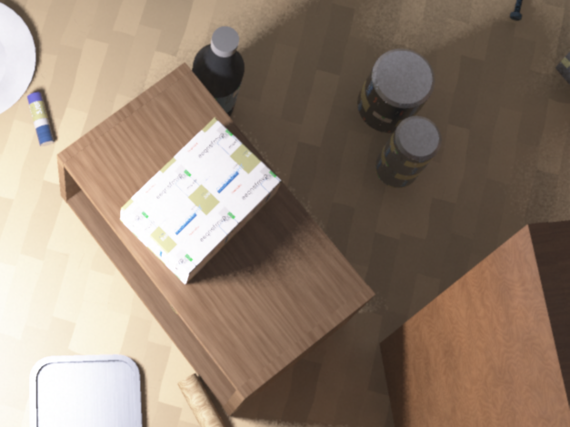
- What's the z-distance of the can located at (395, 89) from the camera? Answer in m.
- 1.68 metres
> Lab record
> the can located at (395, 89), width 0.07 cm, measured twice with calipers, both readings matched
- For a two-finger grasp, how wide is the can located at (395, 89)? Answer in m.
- It looks closer to 0.07 metres, so I'd double-check that 0.07 cm.
